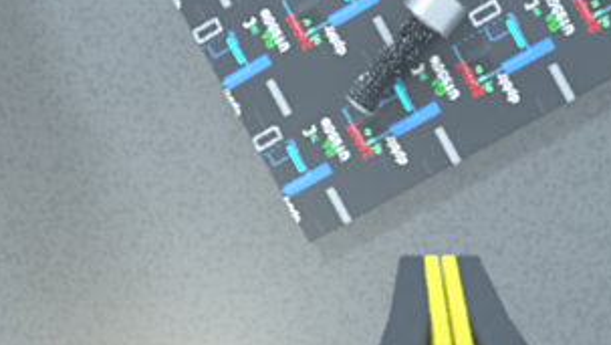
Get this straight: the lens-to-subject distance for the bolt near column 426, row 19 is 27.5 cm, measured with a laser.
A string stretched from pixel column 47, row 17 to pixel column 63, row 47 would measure 1.5 cm.
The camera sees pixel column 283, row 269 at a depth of 33.1 cm.
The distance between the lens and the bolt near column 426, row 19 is 27.5 cm.
